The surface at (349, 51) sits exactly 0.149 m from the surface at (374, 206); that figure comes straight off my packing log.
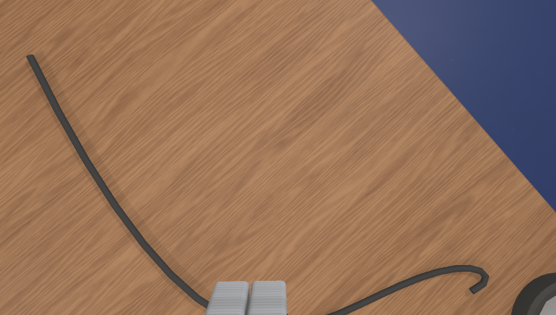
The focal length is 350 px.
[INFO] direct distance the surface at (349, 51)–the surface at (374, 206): 0.149 m.
